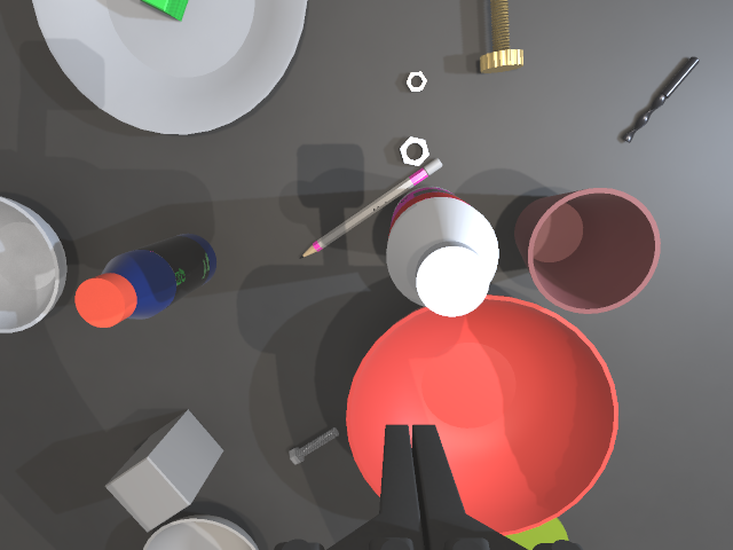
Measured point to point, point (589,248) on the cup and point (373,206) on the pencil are 16 cm apart.
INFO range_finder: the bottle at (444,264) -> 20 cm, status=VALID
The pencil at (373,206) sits 37 cm from the camera.
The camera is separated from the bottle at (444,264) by 20 cm.
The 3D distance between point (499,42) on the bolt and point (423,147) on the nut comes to 9 cm.
